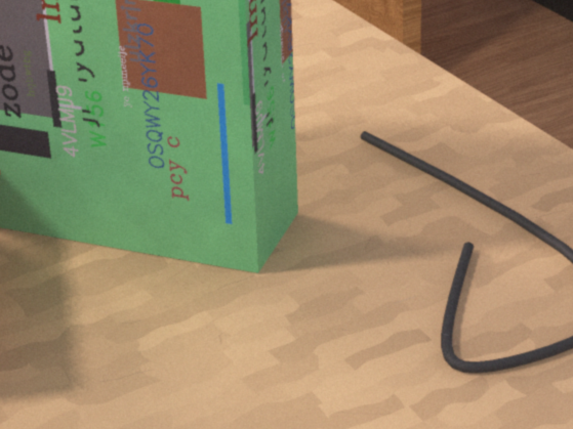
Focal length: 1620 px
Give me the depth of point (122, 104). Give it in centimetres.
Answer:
about 79.4 centimetres
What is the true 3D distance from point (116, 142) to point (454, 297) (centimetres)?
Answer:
about 18.4 centimetres
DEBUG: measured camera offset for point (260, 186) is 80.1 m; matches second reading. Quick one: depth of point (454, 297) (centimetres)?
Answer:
about 78.7 centimetres
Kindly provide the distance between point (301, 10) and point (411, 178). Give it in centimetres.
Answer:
about 23.1 centimetres
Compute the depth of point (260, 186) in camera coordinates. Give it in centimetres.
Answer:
80.1 m can't be right. It looks like about 80.1 centimetres.
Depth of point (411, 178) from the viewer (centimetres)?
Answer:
about 89.4 centimetres
